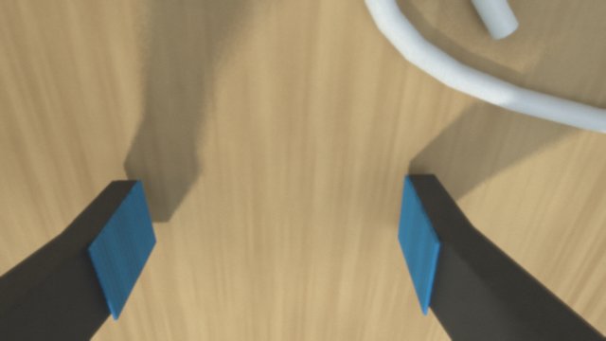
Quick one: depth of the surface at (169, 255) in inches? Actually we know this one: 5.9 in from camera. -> 5.9 in
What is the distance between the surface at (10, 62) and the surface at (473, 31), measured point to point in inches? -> about 5.1 in
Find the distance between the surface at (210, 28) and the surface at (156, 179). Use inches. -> about 2.1 in
